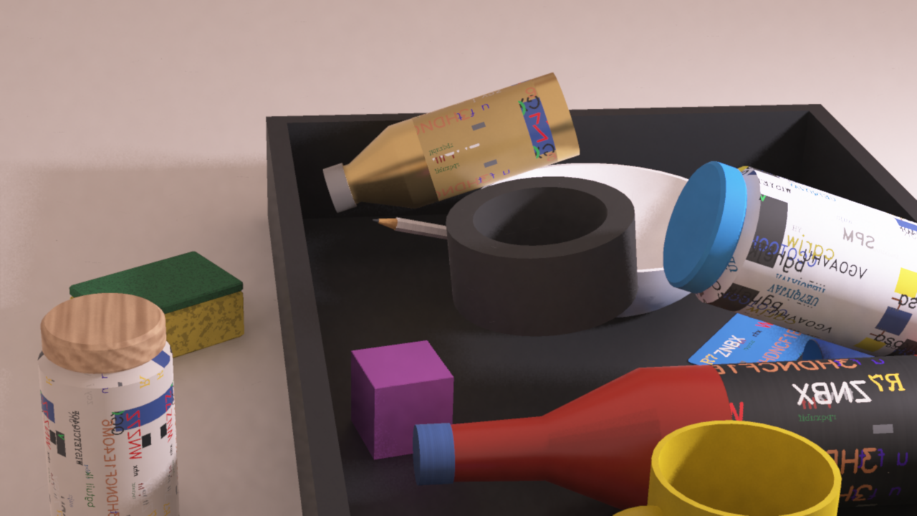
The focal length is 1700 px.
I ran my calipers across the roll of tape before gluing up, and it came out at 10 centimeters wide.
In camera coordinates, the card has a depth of 100.8 centimeters.
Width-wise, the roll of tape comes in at 10 centimeters.
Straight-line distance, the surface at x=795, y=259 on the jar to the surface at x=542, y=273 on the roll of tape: 13.3 centimeters.
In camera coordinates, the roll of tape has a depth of 88.5 centimeters.
